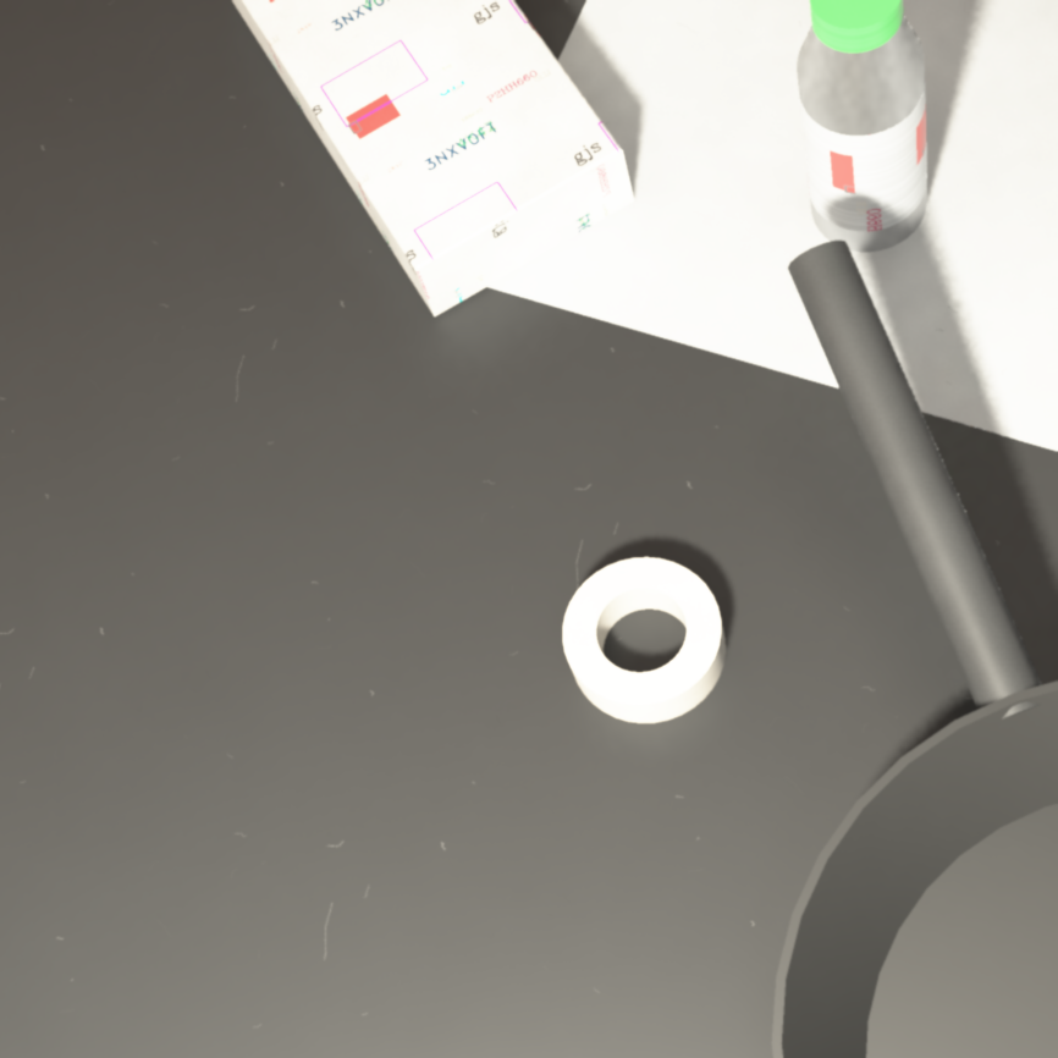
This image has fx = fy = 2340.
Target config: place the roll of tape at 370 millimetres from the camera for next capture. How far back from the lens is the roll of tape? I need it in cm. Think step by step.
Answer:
Real span ≈ 5.4 cm
Edge pixels: (572, 669), (717, 611)
Span in the image = √((717 - 572)² + (669 - 611)²) = 156 px
Distance = focal length · real span / span in the image = 2340 · 5.4 / 156 = 81.0 cm
